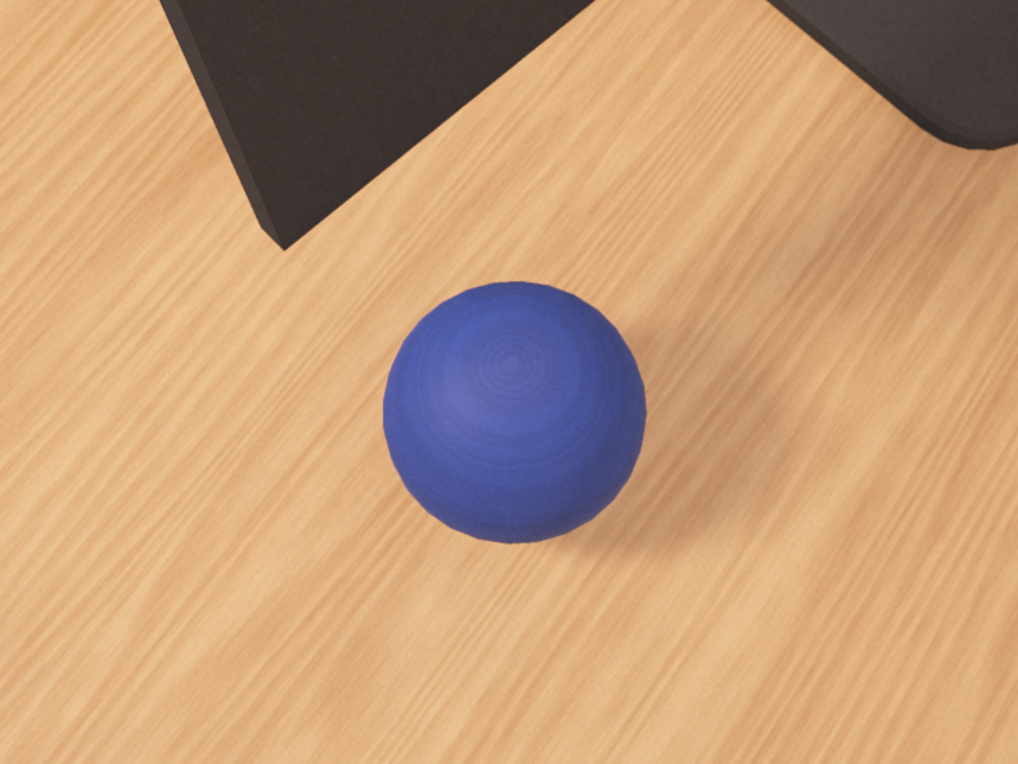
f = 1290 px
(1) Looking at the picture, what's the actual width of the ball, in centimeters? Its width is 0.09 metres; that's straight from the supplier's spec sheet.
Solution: 9 centimetres
